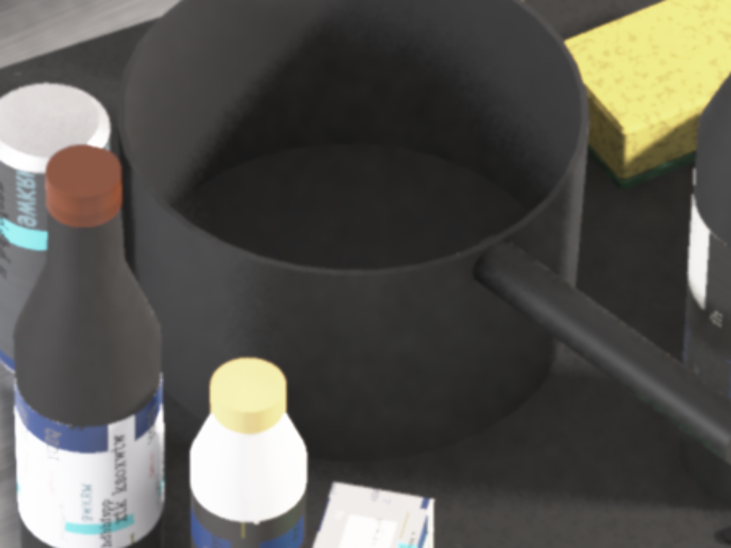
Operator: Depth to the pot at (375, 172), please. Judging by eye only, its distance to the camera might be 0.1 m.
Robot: Roughly 3.1 m from the viewpoint.
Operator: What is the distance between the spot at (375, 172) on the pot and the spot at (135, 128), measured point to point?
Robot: I get 0.14 m.
